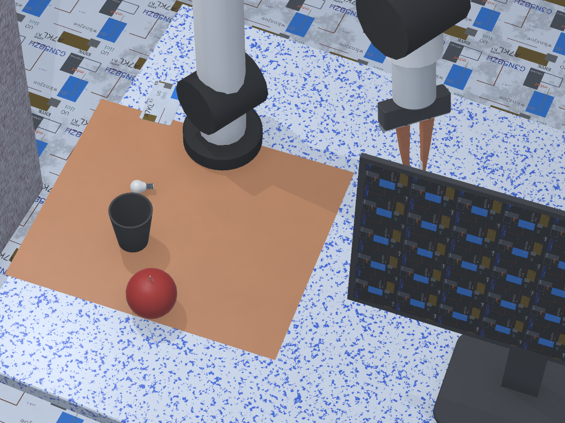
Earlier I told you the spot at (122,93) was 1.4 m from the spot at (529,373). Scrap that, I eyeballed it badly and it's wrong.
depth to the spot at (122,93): 3.83 m
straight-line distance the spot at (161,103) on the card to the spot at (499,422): 0.79 m
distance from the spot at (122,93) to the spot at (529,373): 1.6 m
